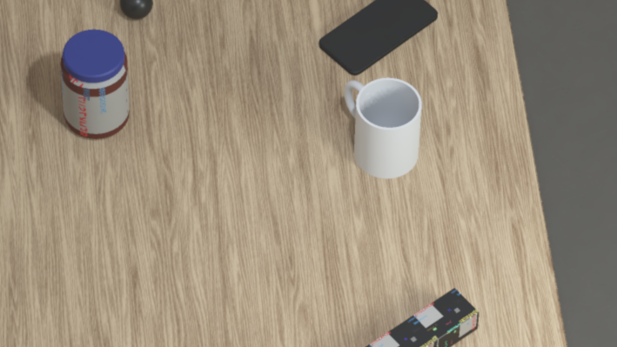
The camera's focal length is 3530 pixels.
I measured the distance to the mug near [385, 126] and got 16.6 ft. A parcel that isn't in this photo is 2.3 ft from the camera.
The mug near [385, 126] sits 16.6 ft from the camera.
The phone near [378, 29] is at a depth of 16.9 ft.
